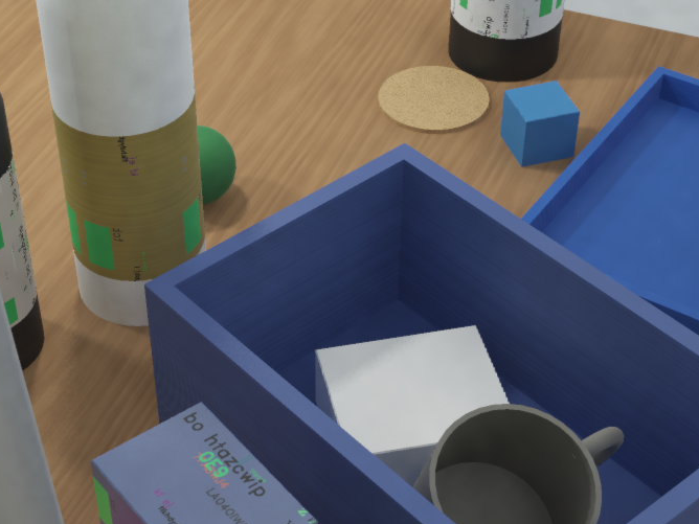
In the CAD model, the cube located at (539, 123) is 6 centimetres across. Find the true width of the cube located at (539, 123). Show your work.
True size ≈ 6.0 cm (given)
There's nothing to calculate: the width is 6.0 cm.
